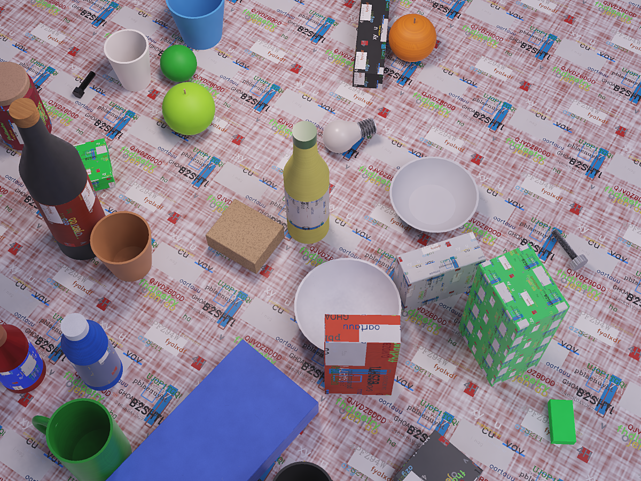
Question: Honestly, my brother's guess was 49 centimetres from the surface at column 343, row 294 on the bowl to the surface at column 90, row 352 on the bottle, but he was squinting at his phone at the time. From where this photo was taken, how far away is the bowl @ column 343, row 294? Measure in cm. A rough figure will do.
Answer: Maybe 124 centimetres.

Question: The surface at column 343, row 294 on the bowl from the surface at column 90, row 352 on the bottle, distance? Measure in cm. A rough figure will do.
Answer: About 35 centimetres.

